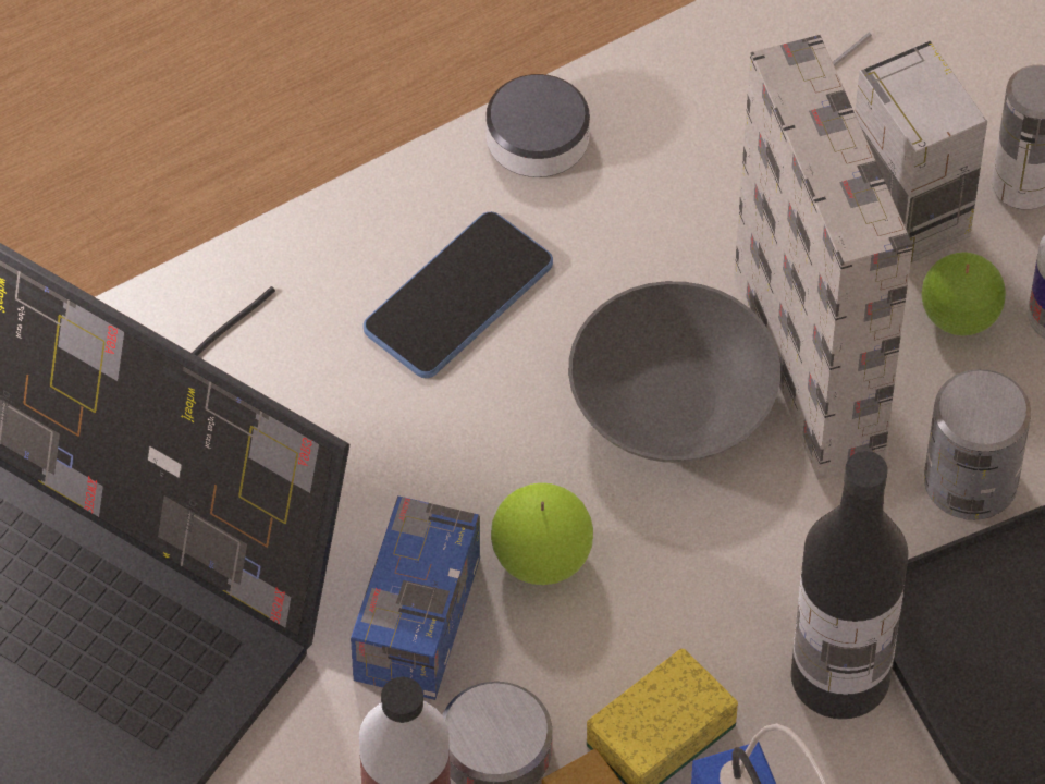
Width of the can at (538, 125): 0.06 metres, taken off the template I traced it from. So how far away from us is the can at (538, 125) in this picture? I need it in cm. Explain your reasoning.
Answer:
Physical size = 6.0 cm (as stated)
Opposite edges: (486, 125), (589, 125)
Size in the image = 589 − 486 = 103 px
Focal length ≈ 4490 px
Depth = focal length × physical size / size in the image = 4490 × 6.0 / 103 = 261.6 cm
